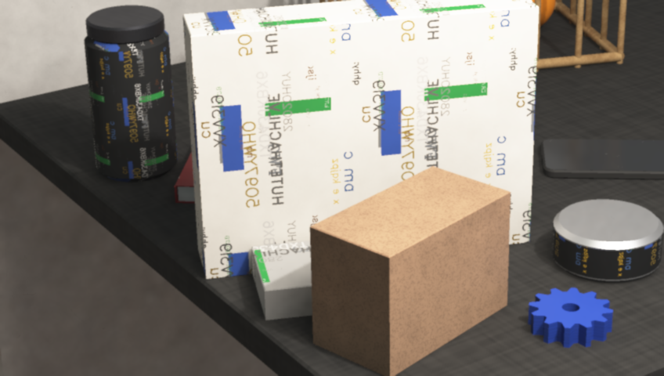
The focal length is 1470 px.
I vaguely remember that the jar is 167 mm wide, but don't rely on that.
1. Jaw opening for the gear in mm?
60
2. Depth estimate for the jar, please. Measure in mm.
1278
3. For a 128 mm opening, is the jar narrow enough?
yep
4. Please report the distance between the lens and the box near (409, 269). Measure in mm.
991
